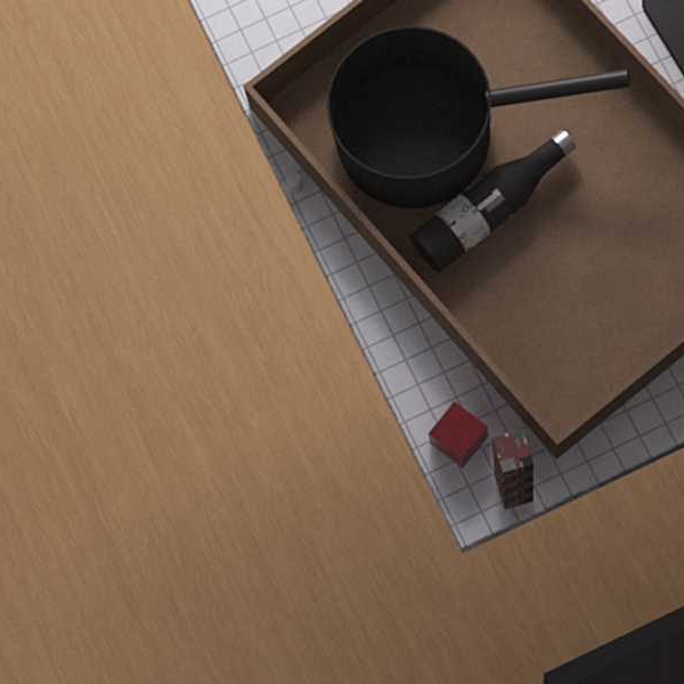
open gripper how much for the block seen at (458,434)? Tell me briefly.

In reality, the block seen at (458,434) is 6 cm wide.

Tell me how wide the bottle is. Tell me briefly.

For the bottle, the width is 6 cm.

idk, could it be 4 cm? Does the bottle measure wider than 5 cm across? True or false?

true

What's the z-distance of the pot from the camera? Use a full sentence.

The distance from the camera to the pot is 290 cm.

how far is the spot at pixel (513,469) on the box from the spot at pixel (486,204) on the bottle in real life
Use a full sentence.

The Euclidean distance from the spot at pixel (486,204) on the bottle to the spot at pixel (513,469) on the box measures 39 cm.

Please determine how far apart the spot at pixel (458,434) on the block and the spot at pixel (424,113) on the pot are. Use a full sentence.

The distance from the spot at pixel (458,434) on the block to the spot at pixel (424,113) on the pot is 43 cm.

